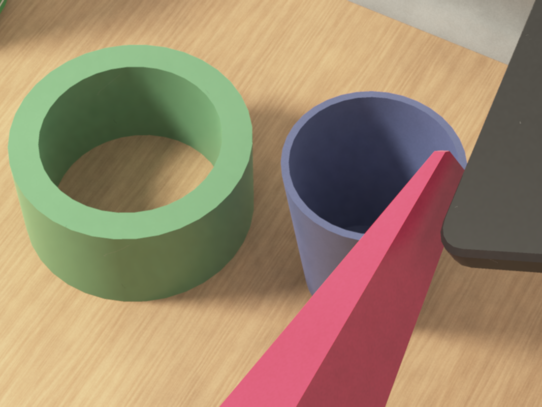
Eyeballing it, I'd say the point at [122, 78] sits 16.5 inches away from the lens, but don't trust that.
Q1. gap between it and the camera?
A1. 23.9 inches.

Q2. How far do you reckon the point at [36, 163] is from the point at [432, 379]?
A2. 7.2 inches.

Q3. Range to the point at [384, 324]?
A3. 14 inches.

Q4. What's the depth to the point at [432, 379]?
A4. 22.4 inches.

